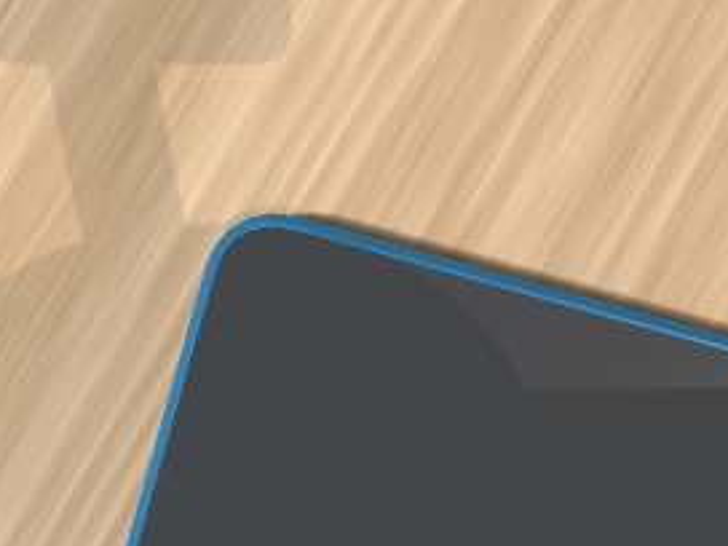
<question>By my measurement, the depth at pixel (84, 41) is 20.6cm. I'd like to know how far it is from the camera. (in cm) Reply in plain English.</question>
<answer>I'll go with the given 20.6cm.</answer>
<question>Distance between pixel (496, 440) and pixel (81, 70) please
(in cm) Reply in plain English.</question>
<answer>It comes to 8.6cm.</answer>
